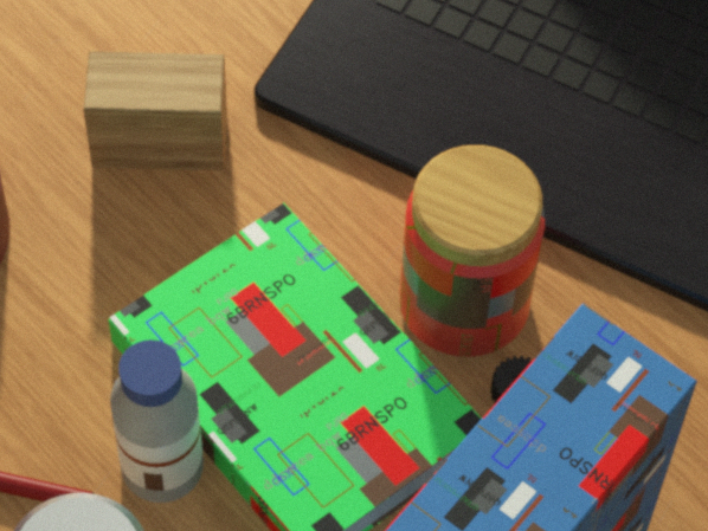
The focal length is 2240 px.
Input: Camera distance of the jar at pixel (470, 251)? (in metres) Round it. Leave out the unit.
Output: 1.11
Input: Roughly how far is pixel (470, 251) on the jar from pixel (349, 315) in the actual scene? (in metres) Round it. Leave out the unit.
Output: 0.1
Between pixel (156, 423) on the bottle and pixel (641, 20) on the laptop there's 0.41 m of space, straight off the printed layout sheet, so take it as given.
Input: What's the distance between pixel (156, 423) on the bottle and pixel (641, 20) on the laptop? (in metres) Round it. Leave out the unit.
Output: 0.41
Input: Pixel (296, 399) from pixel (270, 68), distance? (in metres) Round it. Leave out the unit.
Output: 0.22
